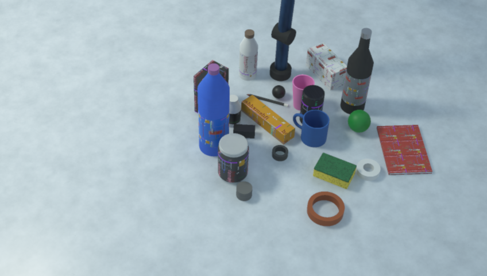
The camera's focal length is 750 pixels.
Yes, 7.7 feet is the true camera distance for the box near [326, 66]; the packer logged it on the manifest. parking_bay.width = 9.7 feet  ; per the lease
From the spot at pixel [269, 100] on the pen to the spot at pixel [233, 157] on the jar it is 1.2 feet.
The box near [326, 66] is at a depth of 7.7 feet.
